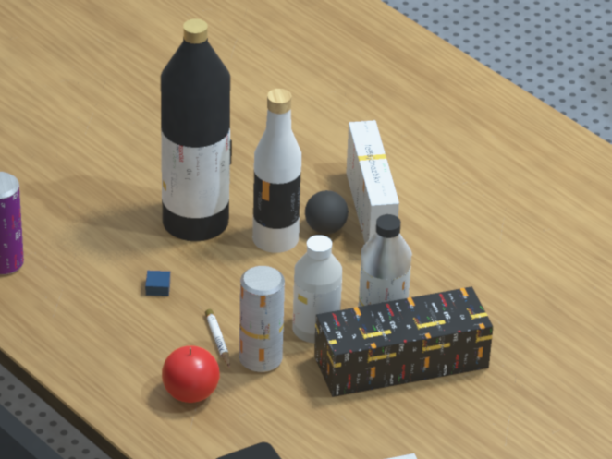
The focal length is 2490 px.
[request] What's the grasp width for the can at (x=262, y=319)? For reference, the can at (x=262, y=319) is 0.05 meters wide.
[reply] 0.05 meters
